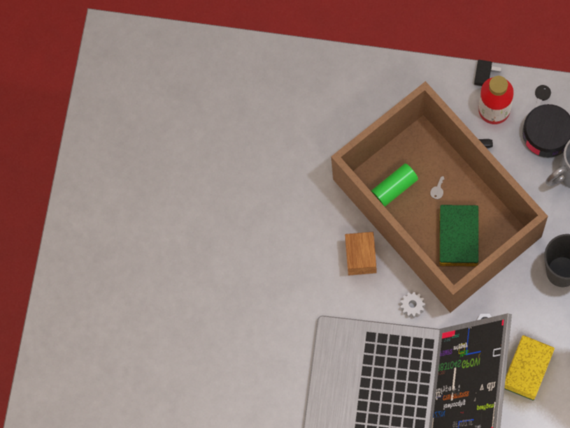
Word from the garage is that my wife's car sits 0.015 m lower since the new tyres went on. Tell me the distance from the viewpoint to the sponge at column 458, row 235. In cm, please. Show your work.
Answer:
Real span ≈ 10.2 cm
Opposite edges: (459, 205), (459, 265)
Apparent span = 265 - 205 = 60 px
Focal length ≈ 1800 px
Distance from the camera = focal length · real span / apparent span = 1800 · 10.2 / 60 = 306.0 cm
